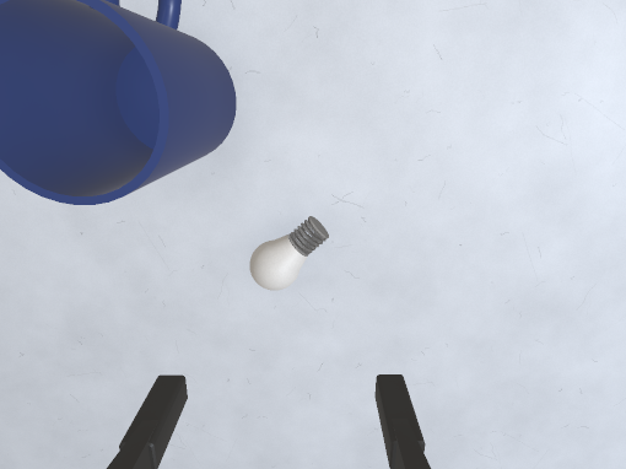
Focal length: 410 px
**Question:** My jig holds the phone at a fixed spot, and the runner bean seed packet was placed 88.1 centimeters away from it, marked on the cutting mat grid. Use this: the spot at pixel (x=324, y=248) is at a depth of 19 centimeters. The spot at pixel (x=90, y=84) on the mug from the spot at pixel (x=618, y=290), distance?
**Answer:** 24.4 centimeters

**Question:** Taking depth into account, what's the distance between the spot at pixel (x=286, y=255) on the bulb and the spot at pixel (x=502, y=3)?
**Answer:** 12.9 centimeters

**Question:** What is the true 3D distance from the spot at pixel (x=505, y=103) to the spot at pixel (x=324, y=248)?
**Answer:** 9.8 centimeters

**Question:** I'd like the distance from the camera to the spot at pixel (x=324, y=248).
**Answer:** 19 centimeters

